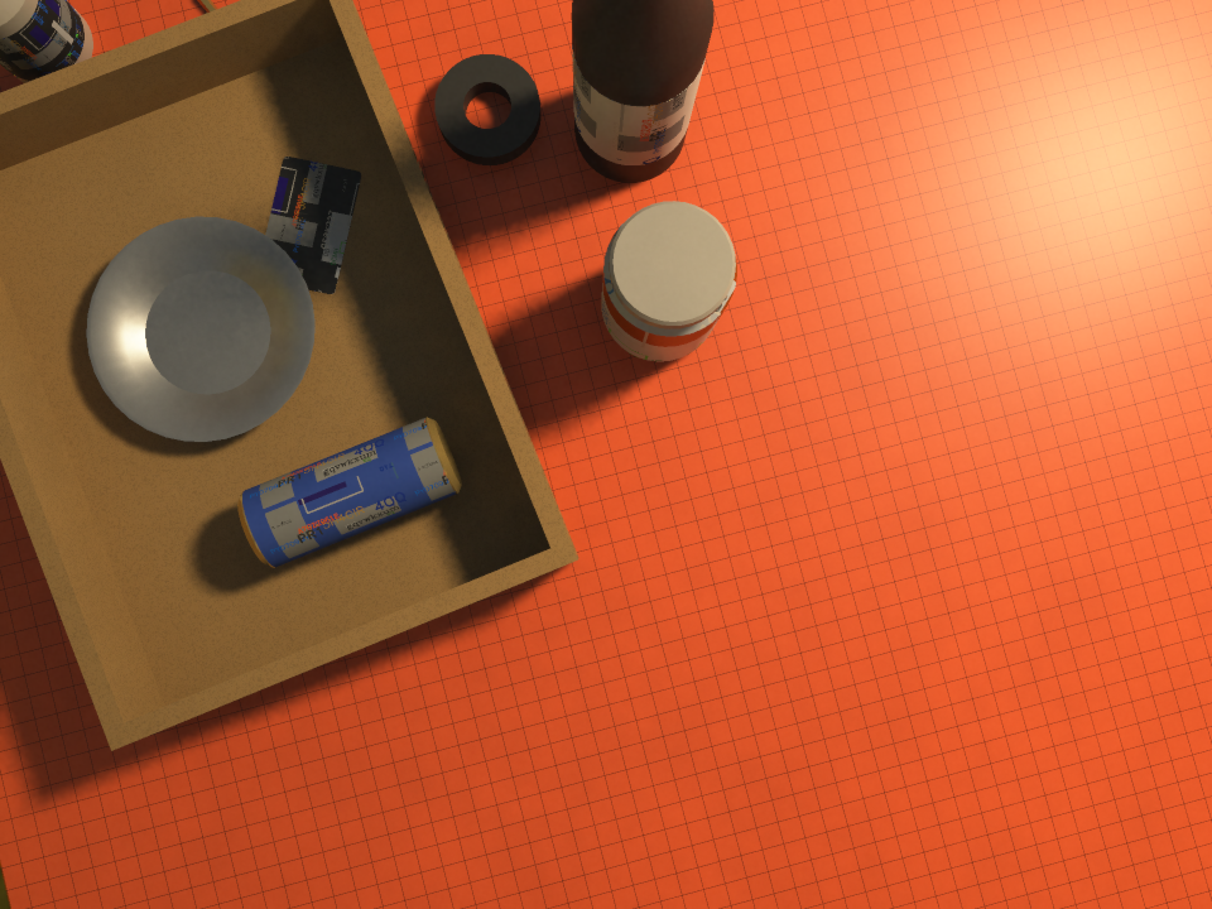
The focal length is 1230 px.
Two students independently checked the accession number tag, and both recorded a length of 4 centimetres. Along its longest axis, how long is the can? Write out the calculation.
Distance from the camera ≈ 76.3 cm
Edges: (245, 534), (450, 452)
Apparent span = √((450 − 245)² + (534 − 452)²) = 221 px
Real span = distance from the camera × apparent span / focal length = 76.3 × 221 / 1230 = 13.7 cm
